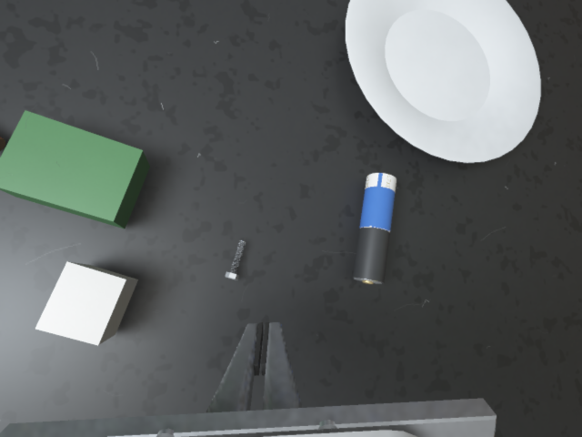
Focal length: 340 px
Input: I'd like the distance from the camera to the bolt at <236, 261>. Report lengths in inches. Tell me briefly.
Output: Somewhere near 7.3 inches.
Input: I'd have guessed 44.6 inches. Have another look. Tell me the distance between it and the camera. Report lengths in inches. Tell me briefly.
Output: Roughly 7.3 inches from the viewpoint.
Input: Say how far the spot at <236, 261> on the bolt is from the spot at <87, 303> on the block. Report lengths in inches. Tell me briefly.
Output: Around 2.8 inches.
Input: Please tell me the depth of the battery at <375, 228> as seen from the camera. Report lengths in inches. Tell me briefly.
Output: I'd estimate 7.7 inches.
